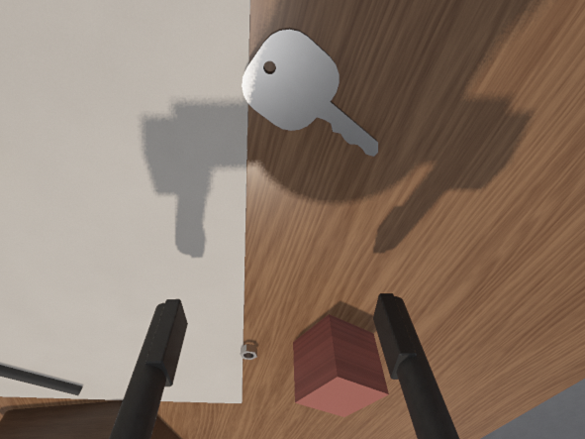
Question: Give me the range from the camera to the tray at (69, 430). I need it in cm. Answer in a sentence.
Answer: The z-distance from the camera to the tray at (69, 430) is 24.6 centimeters.

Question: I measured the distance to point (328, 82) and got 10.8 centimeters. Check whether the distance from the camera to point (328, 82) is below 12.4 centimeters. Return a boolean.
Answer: true

